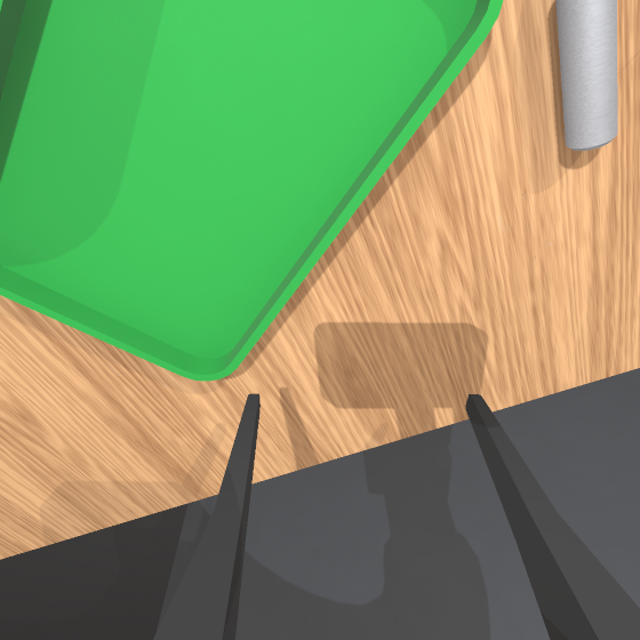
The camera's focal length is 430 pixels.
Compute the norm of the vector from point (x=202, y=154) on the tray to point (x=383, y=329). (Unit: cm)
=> Estimated: 8.7 cm.
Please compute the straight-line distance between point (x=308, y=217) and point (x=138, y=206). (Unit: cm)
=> It's about 5.2 cm.
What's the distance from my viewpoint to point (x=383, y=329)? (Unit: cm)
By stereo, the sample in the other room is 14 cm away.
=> That's 16.4 cm.
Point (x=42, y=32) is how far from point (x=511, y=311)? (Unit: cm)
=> Close to 16.6 cm.
